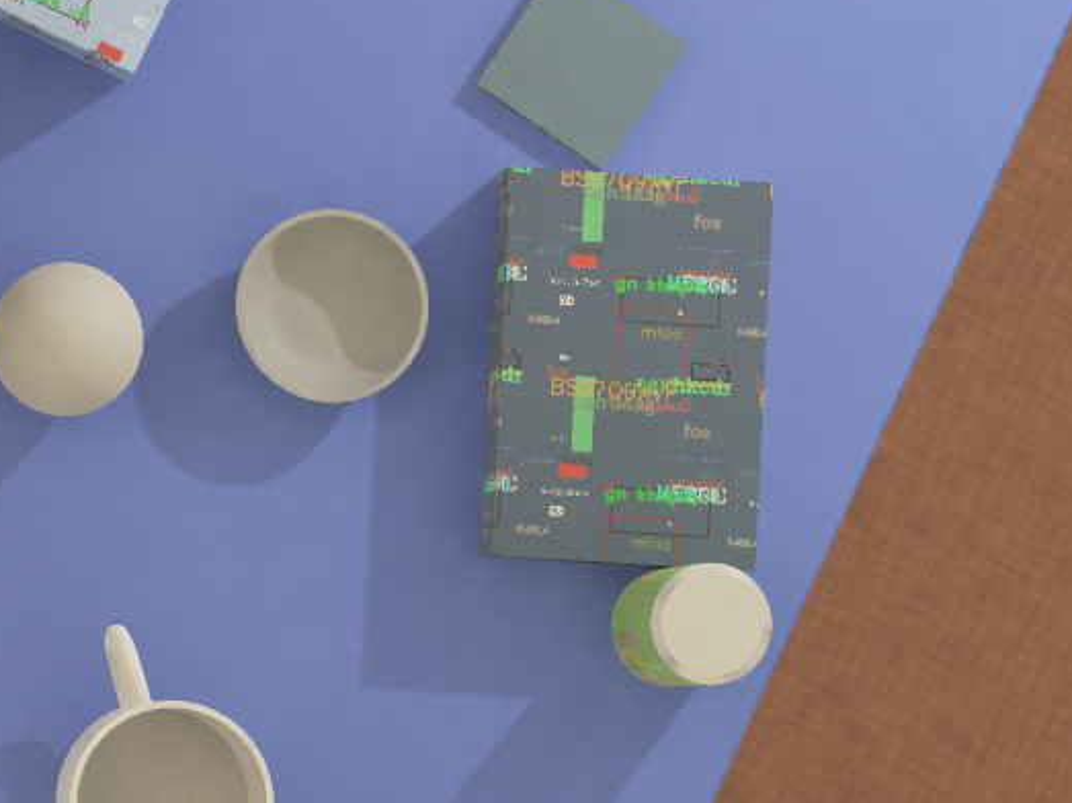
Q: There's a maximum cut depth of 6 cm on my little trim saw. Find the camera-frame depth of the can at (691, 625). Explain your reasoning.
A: Physical size ~ 5.1 cm
Opposite edges: (691, 566), (691, 685)
Size in pixels = 685 - 566 = 119 px
Focal length ~ 7800 px
Distance = focal length * physical size / size in pixels = 7800 * 5.1 / 119 = 334.3 cm
